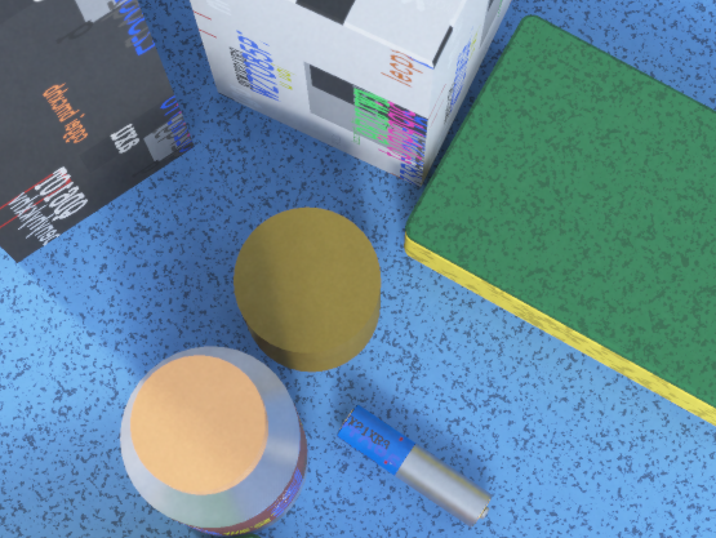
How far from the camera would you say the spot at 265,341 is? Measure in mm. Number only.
509
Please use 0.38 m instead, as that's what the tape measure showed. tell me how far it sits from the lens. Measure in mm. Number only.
380
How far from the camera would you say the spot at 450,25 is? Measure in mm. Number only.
321
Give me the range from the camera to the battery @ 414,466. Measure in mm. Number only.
396
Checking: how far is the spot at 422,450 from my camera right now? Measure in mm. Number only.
399
